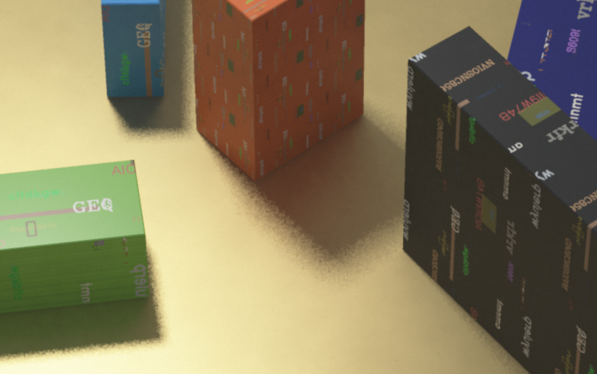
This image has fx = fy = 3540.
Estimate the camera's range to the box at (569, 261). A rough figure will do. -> 2.2m
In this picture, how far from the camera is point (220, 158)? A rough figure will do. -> 2.5m
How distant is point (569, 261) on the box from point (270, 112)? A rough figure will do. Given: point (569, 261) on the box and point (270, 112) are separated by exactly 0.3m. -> 0.3m
